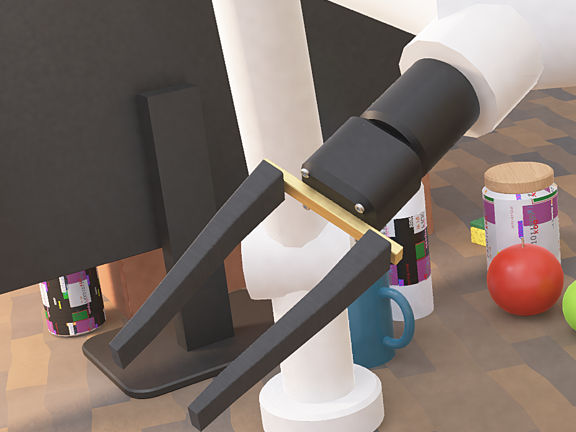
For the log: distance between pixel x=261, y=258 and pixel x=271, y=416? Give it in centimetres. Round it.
Approx. 15 cm.

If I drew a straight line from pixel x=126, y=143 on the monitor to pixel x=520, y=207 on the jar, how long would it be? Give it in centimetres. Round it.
Approx. 43 cm.

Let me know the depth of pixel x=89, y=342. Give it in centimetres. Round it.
Approx. 124 cm.

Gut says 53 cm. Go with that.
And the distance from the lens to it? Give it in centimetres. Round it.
Approx. 124 cm.

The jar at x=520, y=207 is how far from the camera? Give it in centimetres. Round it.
Approx. 124 cm.

